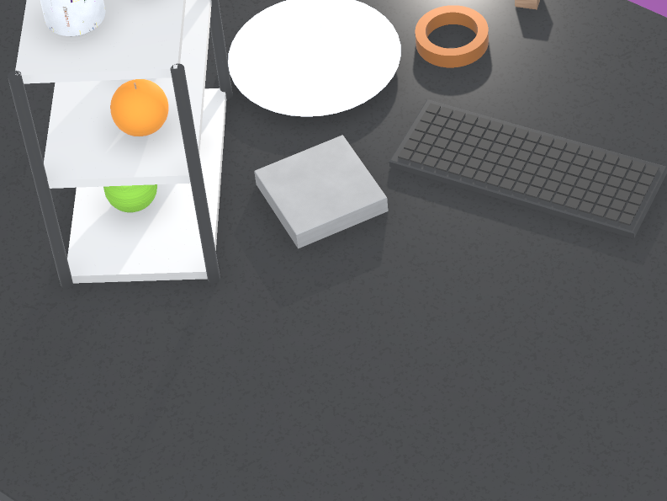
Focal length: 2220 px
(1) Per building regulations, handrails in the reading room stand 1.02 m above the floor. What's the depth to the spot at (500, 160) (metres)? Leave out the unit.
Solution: 3.06
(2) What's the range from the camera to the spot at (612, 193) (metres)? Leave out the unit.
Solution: 3.01
